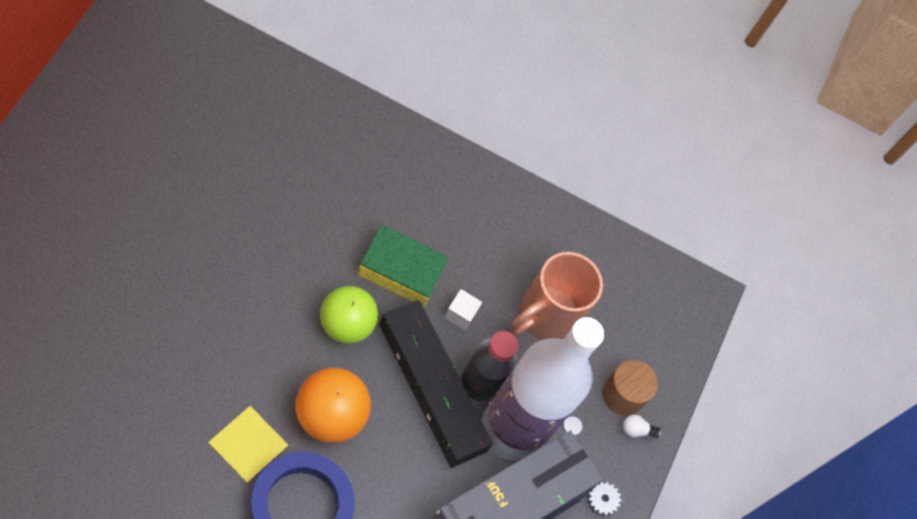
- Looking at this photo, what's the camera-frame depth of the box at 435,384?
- Its depth is about 159 centimeters.
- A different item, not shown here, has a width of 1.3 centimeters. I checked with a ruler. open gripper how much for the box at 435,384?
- 5 centimeters, roughly.
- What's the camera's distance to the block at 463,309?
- Depth: 164 centimeters.
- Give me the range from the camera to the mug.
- 169 centimeters from the camera.
